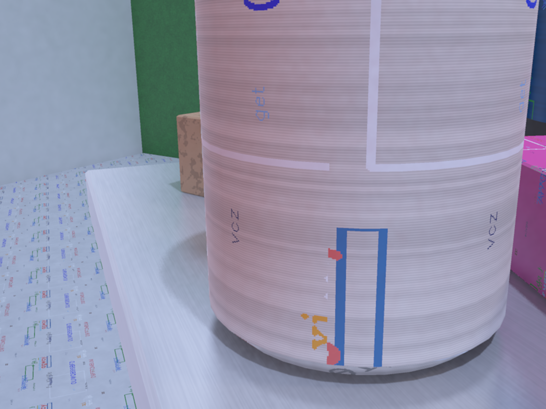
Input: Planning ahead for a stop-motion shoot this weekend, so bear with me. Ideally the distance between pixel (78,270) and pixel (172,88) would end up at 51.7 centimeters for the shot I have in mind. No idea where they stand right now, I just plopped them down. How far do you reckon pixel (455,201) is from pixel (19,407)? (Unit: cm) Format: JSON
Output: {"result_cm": 156.9}
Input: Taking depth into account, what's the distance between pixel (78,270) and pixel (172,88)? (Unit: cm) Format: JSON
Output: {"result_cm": 212.4}
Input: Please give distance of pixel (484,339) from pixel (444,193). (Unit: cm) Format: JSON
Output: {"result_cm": 4.6}
